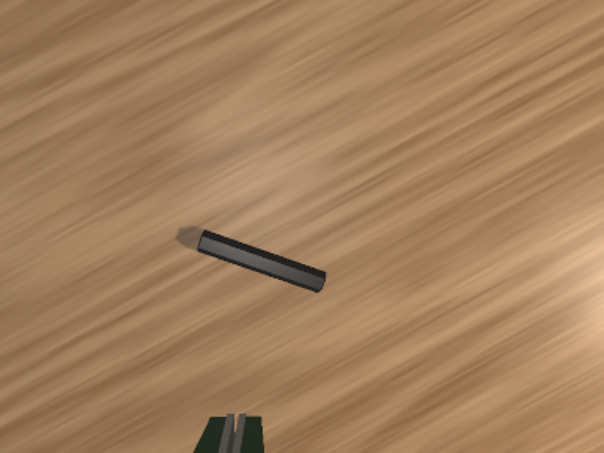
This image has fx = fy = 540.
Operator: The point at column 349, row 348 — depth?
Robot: 0.22 m
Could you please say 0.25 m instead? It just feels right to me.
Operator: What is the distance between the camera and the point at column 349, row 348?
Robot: 0.22 m
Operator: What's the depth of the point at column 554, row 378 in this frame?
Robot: 0.23 m
